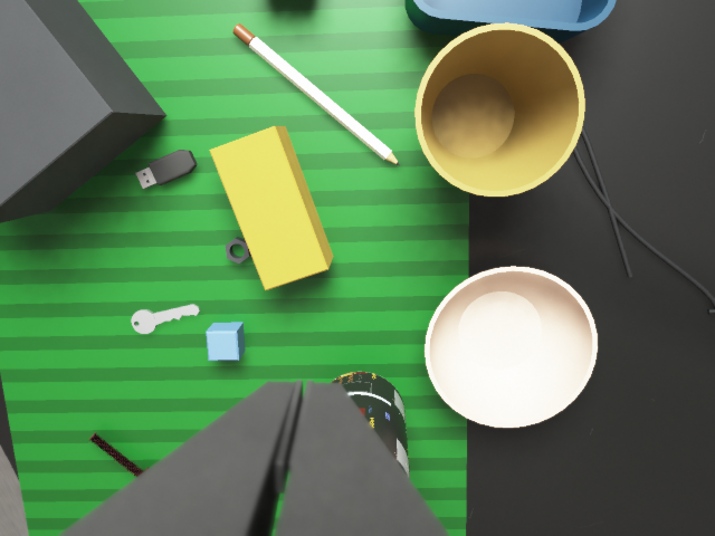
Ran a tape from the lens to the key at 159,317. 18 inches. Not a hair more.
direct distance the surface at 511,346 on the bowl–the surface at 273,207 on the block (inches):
8
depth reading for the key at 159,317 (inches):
18
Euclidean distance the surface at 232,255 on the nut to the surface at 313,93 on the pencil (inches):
5.1
